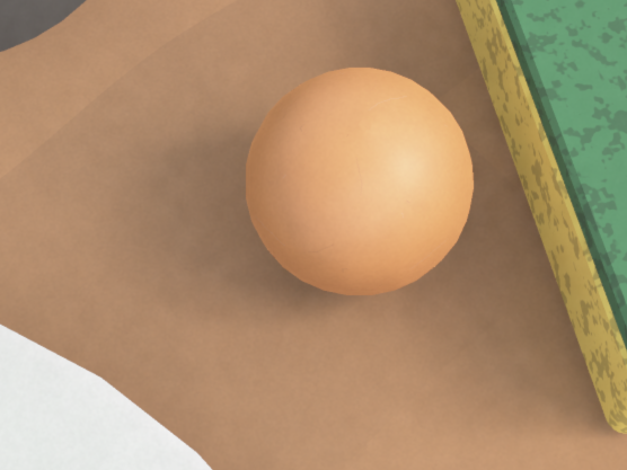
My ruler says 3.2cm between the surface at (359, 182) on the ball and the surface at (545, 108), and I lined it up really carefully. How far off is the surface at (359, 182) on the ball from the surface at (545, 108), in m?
0.032 meters
